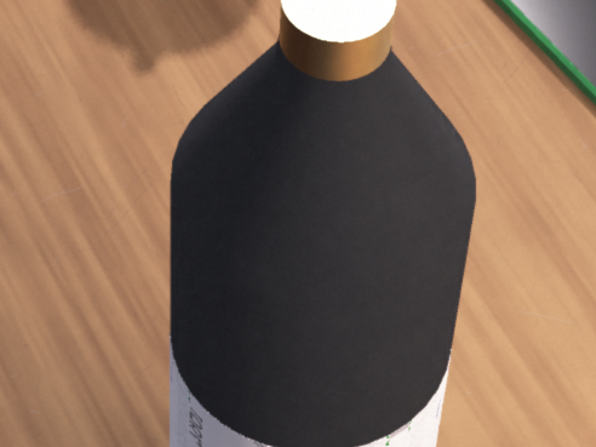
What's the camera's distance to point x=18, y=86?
Approximately 1019 millimetres
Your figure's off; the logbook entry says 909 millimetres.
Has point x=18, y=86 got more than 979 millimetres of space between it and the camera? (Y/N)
N
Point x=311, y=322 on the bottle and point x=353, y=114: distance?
Approximately 58 millimetres
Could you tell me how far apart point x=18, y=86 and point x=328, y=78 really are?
Approximately 354 millimetres
